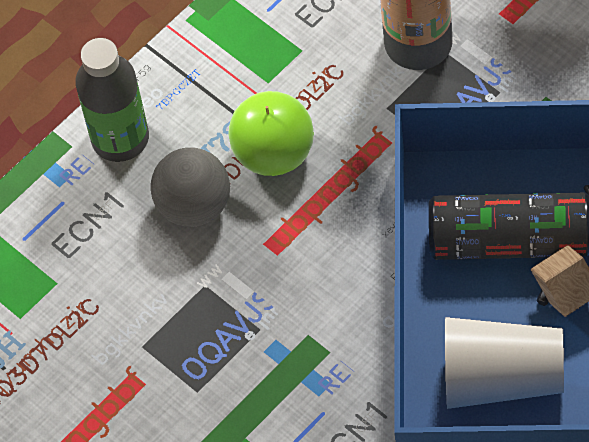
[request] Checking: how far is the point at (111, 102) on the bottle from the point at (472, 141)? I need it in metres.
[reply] Estimated: 0.31 metres.
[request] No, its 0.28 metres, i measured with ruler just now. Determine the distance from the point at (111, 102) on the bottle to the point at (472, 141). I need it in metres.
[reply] 0.28 metres, as you mentioned.
